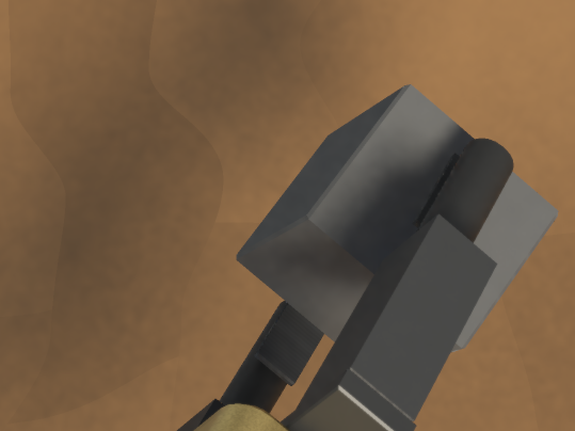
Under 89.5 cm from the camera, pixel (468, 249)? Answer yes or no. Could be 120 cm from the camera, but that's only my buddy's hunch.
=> Yes
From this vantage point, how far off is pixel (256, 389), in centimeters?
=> 57.1 cm
